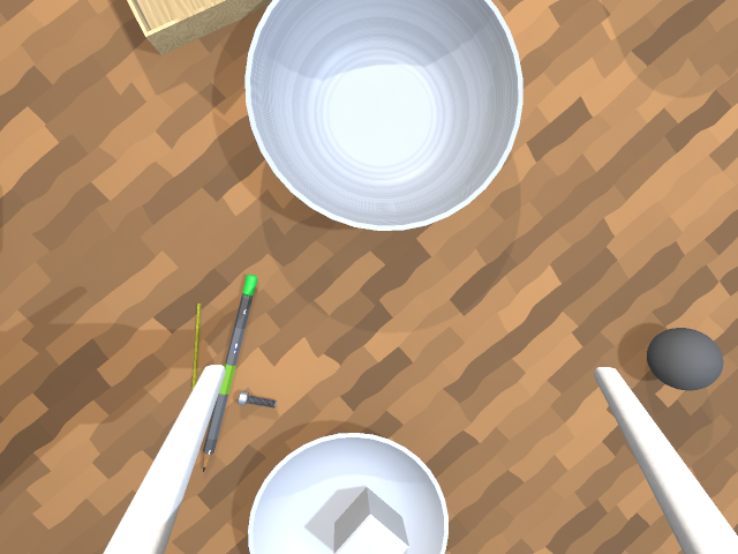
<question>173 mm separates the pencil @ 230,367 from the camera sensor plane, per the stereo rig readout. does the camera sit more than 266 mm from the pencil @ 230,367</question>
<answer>No</answer>
